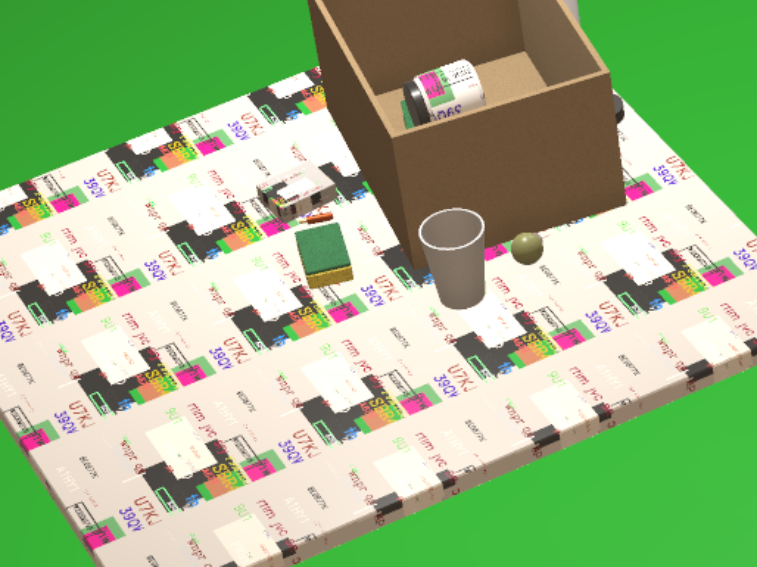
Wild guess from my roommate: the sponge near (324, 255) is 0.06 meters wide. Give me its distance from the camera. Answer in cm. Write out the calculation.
Real size ≈ 6.0 cm
Edge pixels: (302, 261), (346, 250)
Size in the image = sqrt((346 - 302)^2 + (261 - 250)^2) = 45 px
Focal length ≈ 3960 px
Depth = focal length * real size / size in the image = 3960 * 6.0 / 45 = 528.0 cm
